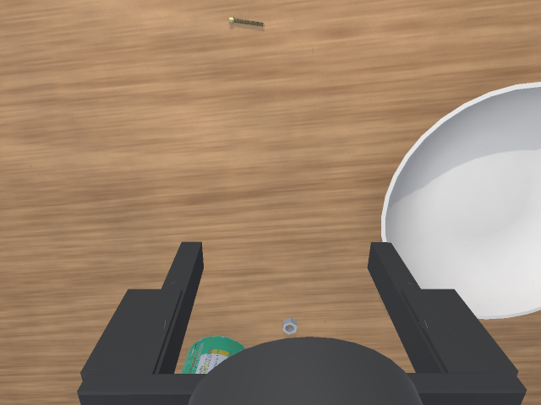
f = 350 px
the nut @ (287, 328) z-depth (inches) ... 13.2
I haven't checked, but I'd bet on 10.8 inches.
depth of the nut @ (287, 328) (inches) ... 13.2
